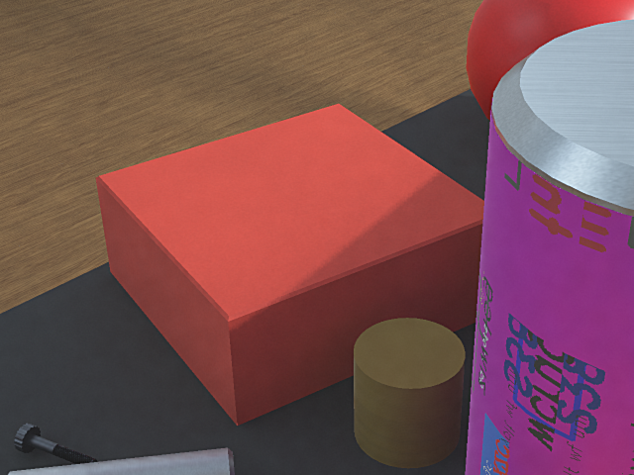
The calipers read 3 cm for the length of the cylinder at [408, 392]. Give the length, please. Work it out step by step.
Physical span ≈ 3.0 cm (as stated)
Answer: 3.0 cm
